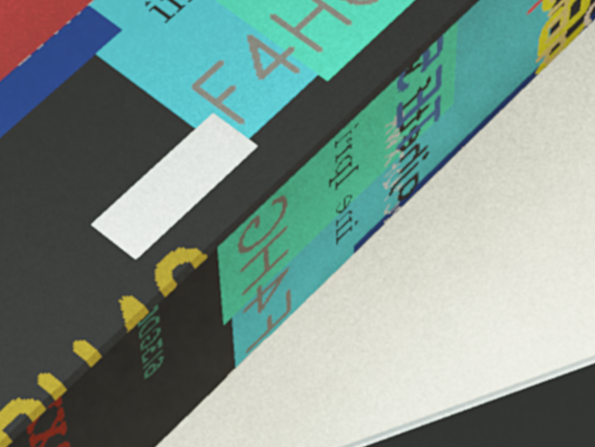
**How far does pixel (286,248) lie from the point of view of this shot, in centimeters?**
40.9cm

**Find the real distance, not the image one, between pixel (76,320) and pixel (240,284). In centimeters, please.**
3cm

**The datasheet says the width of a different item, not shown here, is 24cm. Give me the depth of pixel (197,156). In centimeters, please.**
39.7cm

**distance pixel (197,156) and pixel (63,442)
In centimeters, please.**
4.4cm

